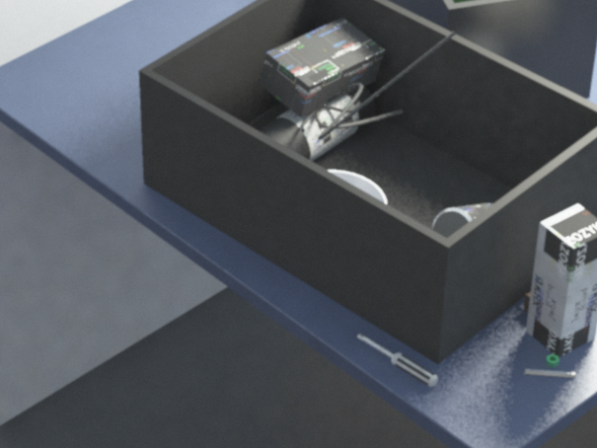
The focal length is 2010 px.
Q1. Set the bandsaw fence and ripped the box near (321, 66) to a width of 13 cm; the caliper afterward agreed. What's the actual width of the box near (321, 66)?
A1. 13 cm

